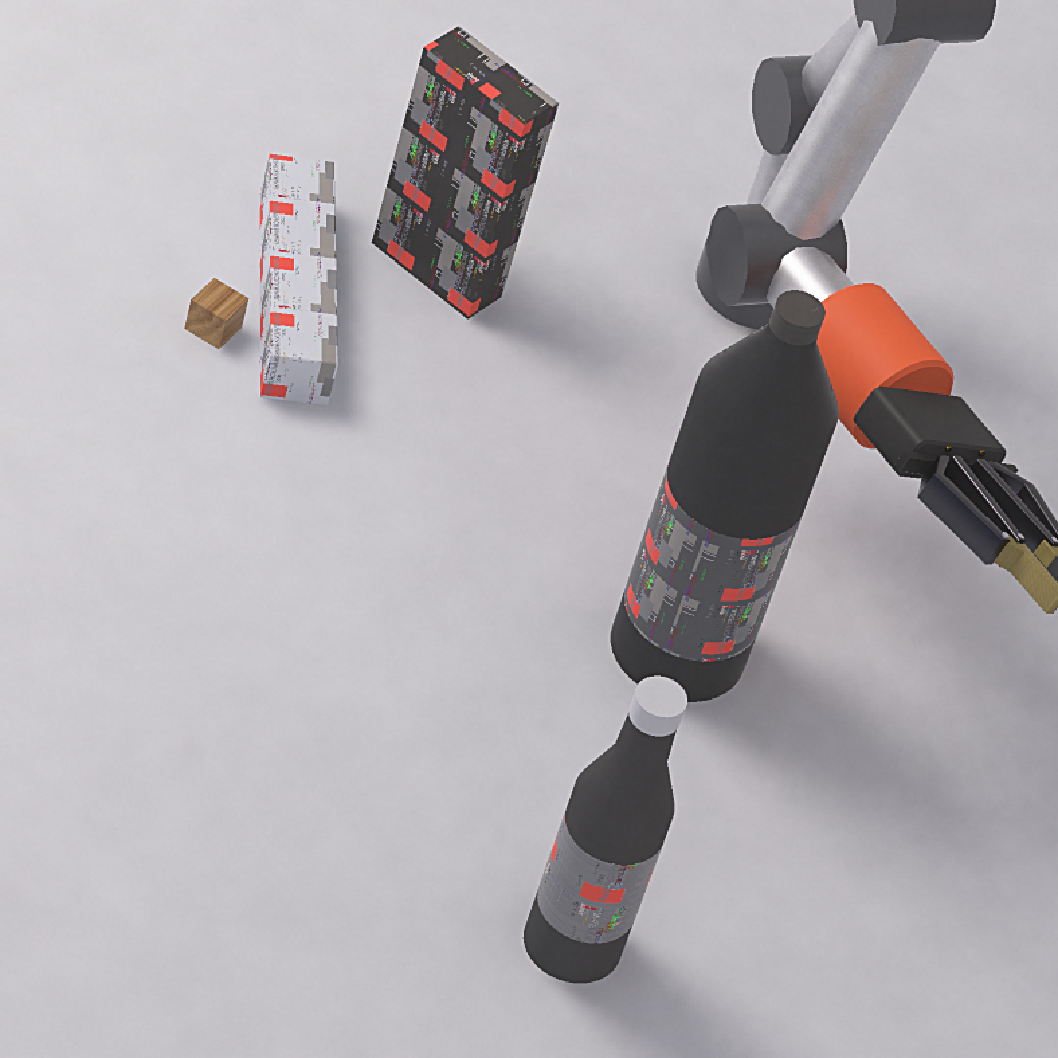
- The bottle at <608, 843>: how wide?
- 6 cm
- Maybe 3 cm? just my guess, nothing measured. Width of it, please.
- 6 cm
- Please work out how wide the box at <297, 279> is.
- 5 cm
